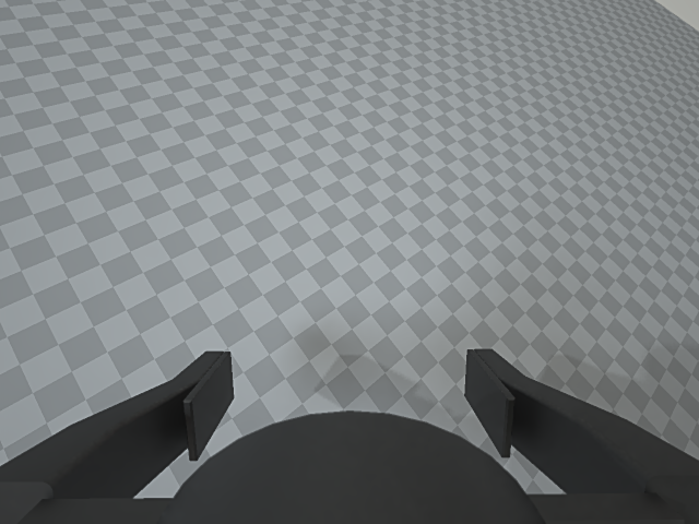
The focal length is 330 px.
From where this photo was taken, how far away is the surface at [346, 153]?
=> Approx. 230 mm
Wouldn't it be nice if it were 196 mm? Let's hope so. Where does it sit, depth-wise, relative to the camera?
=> Approx. 230 mm
